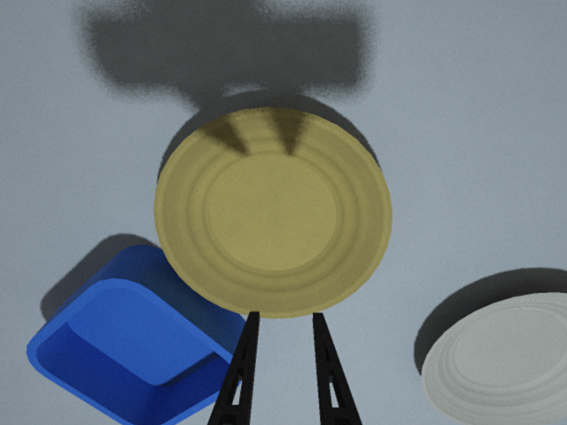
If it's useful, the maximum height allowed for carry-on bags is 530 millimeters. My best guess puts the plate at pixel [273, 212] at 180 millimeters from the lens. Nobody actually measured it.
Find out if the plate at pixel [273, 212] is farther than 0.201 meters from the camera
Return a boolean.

True

